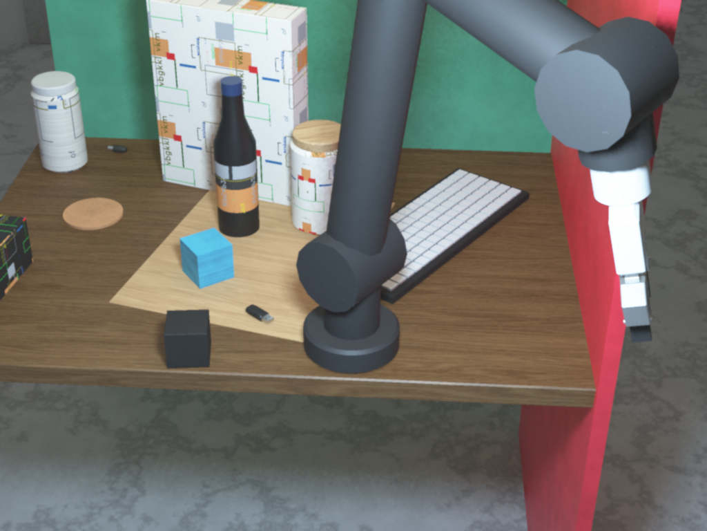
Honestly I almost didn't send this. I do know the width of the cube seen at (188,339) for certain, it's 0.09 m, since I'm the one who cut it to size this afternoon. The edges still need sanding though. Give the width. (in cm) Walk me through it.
True size ≈ 9.0 cm (given)
Answer: 9.0 cm
